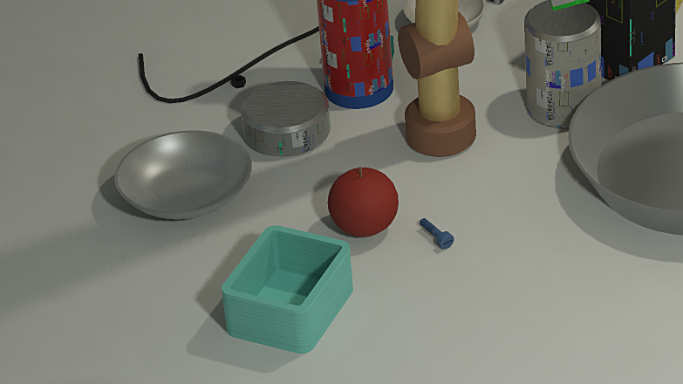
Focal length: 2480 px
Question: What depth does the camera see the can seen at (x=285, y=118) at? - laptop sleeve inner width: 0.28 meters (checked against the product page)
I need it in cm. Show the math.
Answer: Physical size ≈ 8.3 cm
Edges: (243, 122), (329, 114)
Size in pixels = √((329 − 243)² + (122 − 114)²) = 86 px
Distance = focal length × physical size ÷ size in pixels = 2480 × 8.3 ÷ 86 = 239.3 cm
